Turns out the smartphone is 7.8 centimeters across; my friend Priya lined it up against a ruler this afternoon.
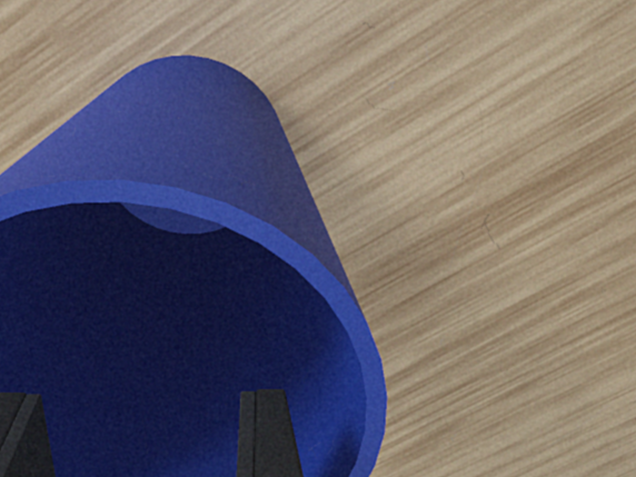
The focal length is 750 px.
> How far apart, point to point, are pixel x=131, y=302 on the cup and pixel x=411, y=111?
About 9 centimeters.
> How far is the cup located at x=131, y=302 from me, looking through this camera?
About 18.2 centimeters.
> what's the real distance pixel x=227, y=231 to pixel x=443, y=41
About 7.7 centimeters.
